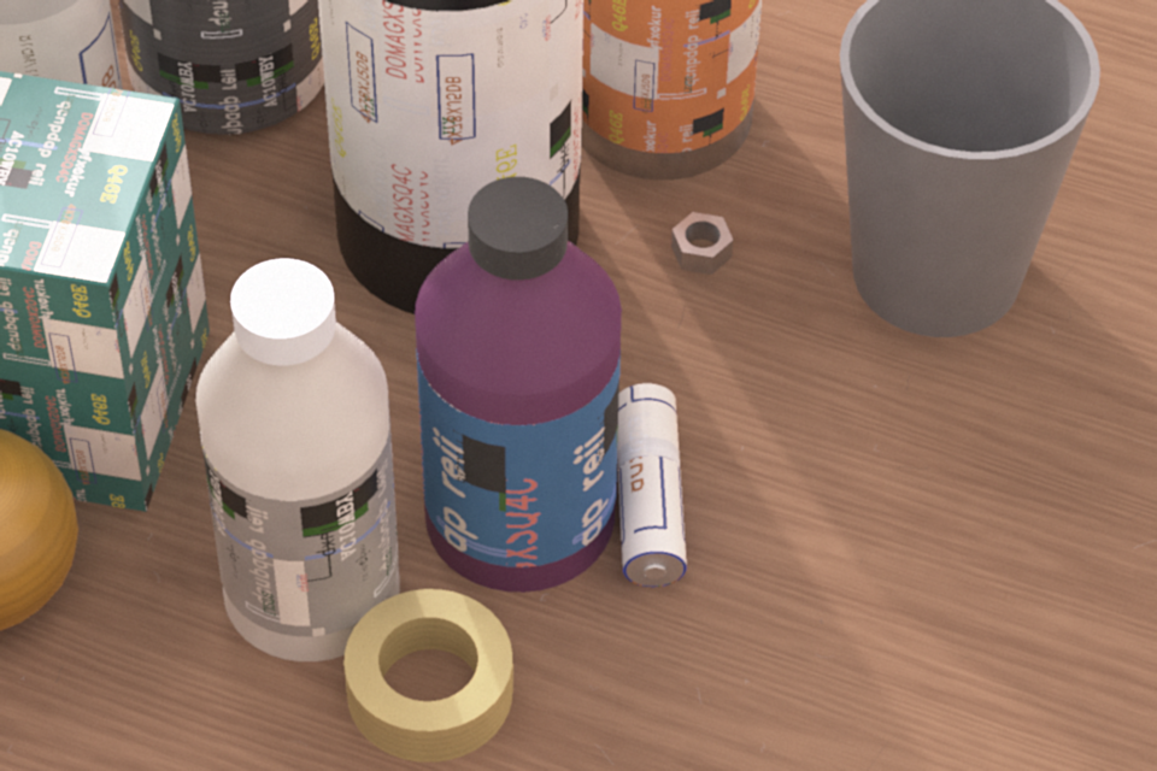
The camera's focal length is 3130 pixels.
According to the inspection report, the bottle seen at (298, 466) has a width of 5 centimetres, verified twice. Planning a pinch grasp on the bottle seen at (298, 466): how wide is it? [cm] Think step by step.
Actual size = 5.0 cm (from the question)
So the width is 5.0 cm.
